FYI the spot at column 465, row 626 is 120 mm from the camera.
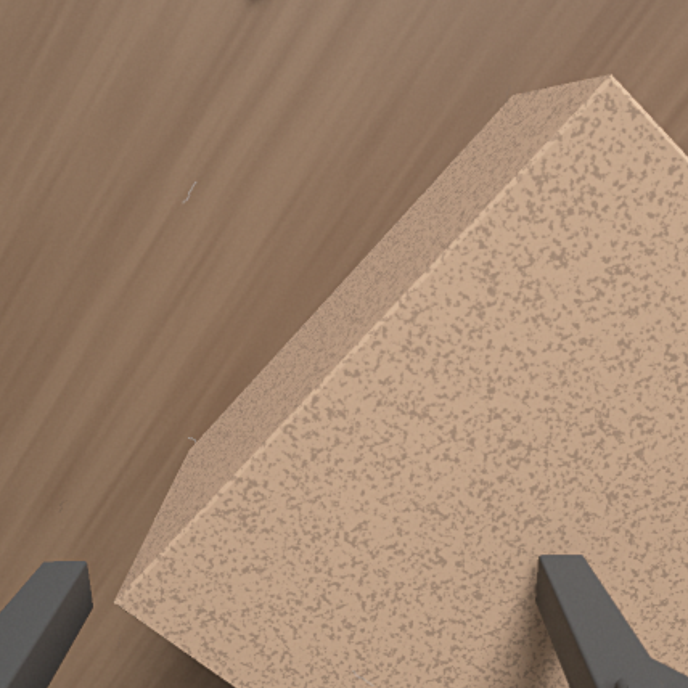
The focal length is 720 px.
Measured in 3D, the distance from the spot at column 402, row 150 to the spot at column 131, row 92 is 59 mm.
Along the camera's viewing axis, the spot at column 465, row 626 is 120 mm out.
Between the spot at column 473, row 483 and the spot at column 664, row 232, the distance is 47 mm.
